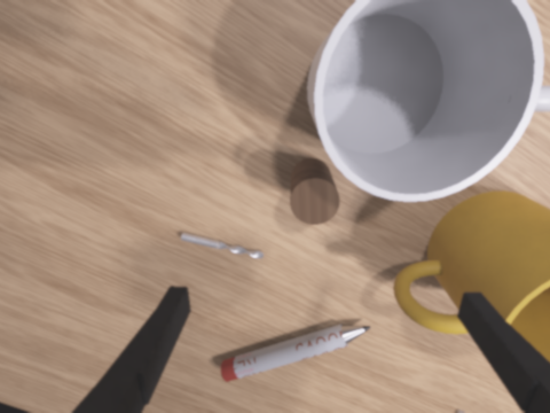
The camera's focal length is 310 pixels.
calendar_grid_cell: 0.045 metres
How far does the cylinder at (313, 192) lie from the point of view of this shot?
It's about 0.16 metres away.

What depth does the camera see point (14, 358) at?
Point (14, 358) sits about 0.29 metres away.

